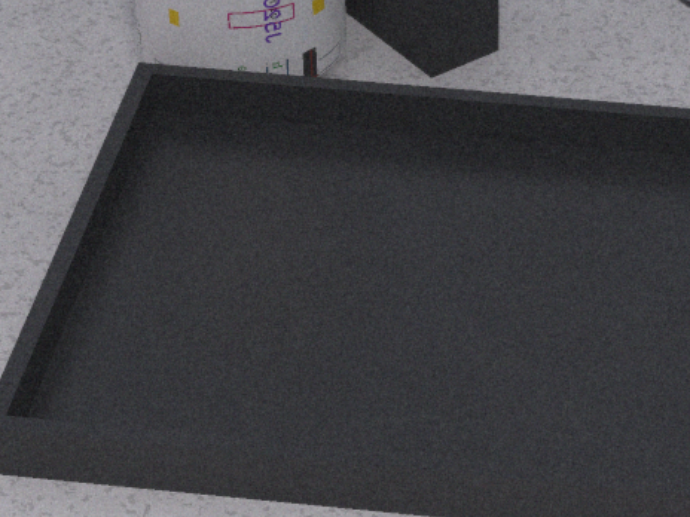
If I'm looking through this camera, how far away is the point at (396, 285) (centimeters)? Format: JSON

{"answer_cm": 114.5}

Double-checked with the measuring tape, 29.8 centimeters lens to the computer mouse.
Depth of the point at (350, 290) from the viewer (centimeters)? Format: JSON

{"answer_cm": 114.4}

